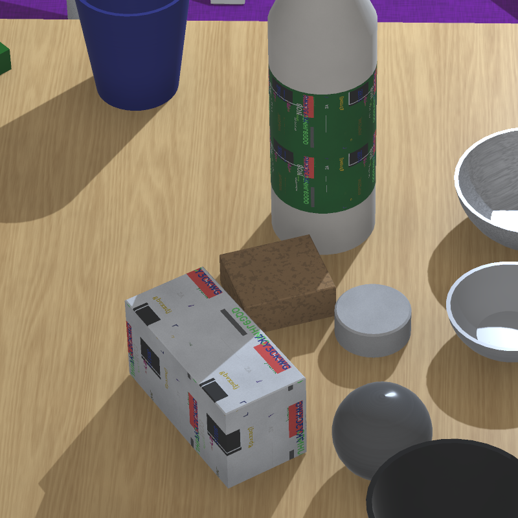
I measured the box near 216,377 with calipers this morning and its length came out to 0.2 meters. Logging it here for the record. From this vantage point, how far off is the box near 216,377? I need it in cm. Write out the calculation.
Physical size ≈ 20.0 cm (as stated)
Opposite edges: (145, 291), (289, 459)
Apparent size = sqrt((289 - 145)^2 + (459 - 291)^2) = 221 px
Focal length ≈ 3040 px
Distance from the camera = focal length * physical size / apparent size = 3040 * 20.0 / 221 = 275.1 cm
